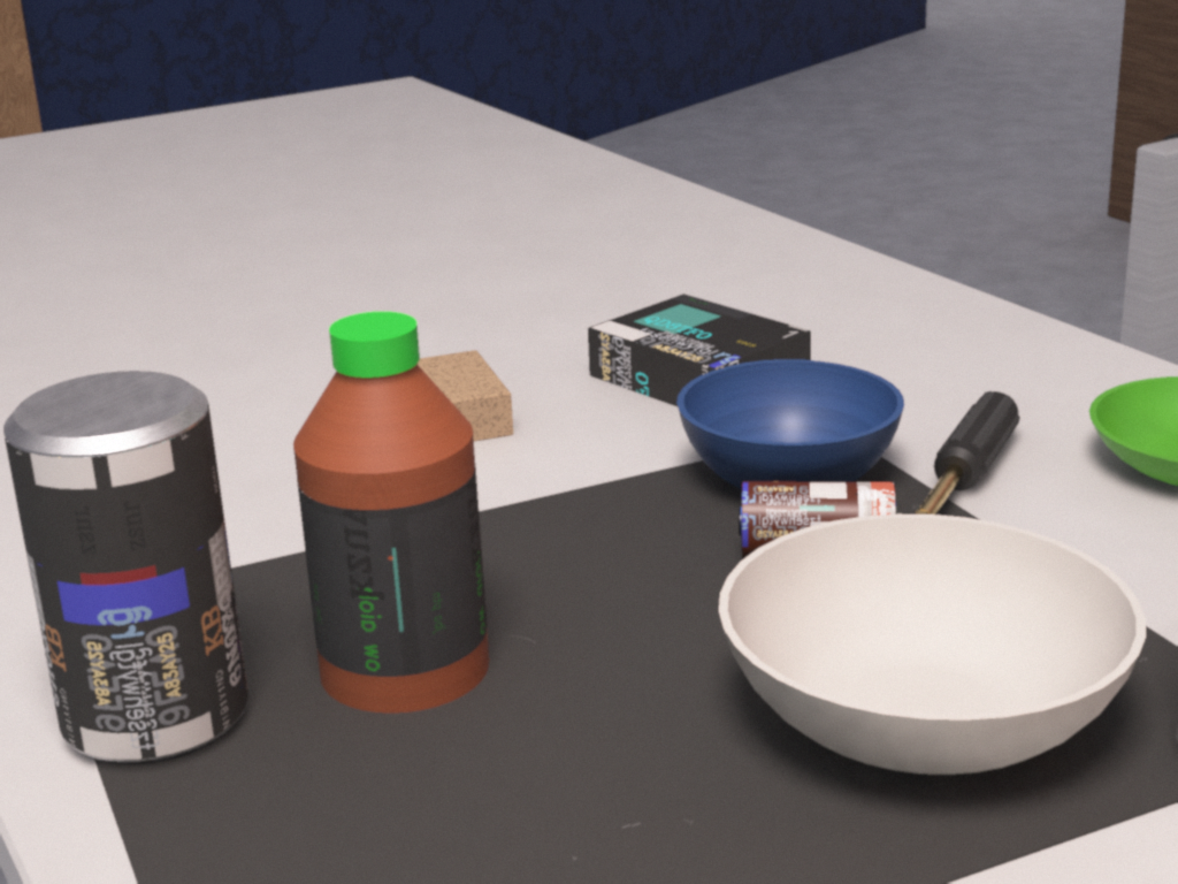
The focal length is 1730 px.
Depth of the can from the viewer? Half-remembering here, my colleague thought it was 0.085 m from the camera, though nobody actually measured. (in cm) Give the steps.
Physical size ≈ 6.4 cm
Edge pixels: (32, 585), (228, 549)
Apparent size = √((228 − 32)² + (585 − 549)²) = 199 px
Depth = focal length × physical size ÷ apparent size = 1730 × 6.4 ÷ 199 = 55.6 cm
